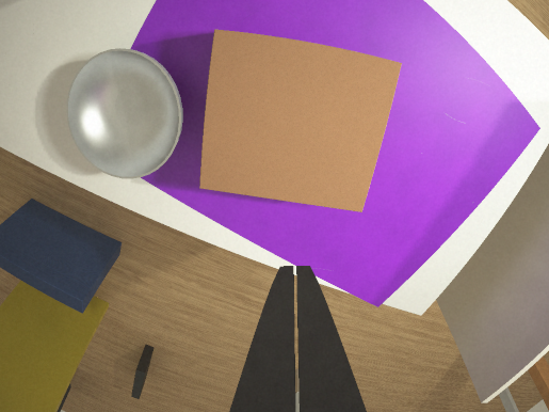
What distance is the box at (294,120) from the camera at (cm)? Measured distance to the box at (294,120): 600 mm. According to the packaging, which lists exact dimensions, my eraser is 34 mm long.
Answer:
60 cm
